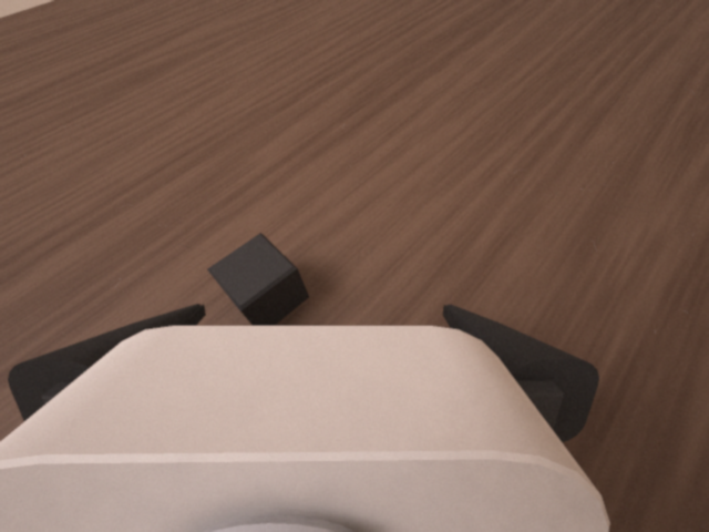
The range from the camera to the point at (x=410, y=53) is 33.3 cm.
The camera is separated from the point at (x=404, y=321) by 16.6 cm.
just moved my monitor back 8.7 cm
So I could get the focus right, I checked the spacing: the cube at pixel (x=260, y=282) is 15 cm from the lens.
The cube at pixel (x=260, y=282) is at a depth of 15 cm.
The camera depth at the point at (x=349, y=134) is 26.6 cm.
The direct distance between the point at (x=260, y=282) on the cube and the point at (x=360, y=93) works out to 23.4 cm.
